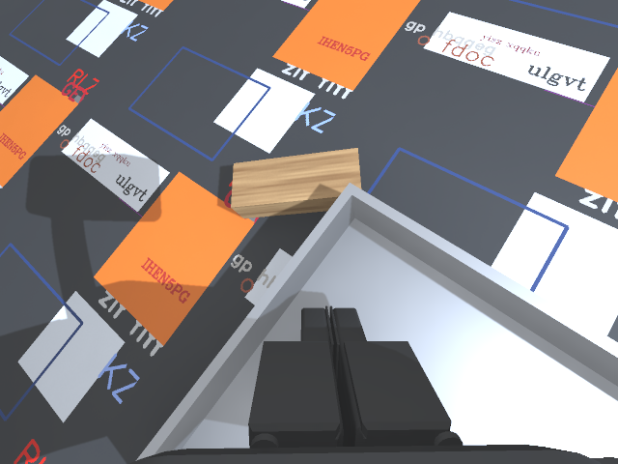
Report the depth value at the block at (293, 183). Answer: 5.1 in.
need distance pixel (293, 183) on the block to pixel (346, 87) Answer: 2.7 in.
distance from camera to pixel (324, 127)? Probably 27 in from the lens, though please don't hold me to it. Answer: 6 in.
